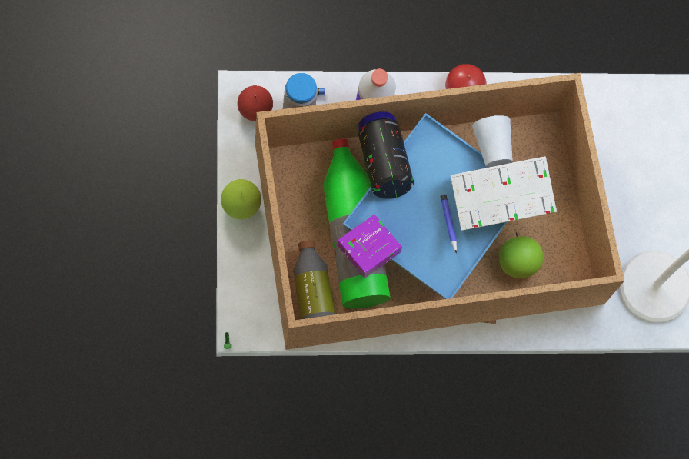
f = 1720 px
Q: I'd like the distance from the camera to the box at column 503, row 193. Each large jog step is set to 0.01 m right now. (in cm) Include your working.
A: Physical span: about 17.1 cm
Edges: (456, 203), (550, 184)
Span in the image = sqrt((550 - 456)^2 + (203 - 184)^2) = 96 px
Distance from the camera = focal length * physical span / span in the image = 1720 * 17.1 / 96 = 306.4 cm
